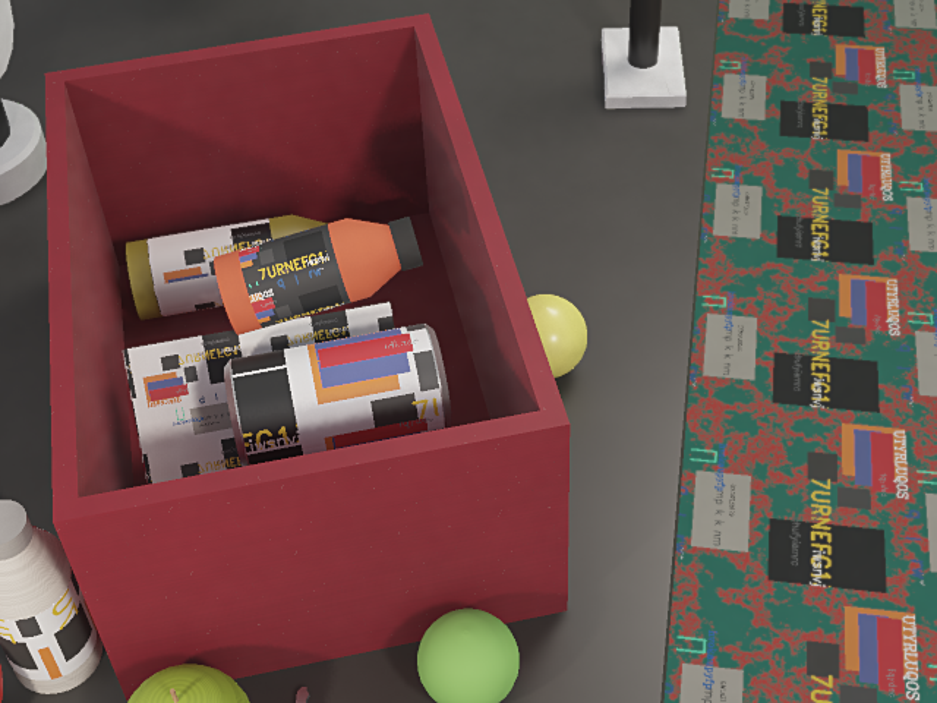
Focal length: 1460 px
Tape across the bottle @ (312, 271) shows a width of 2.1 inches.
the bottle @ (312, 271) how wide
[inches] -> 2.1 inches
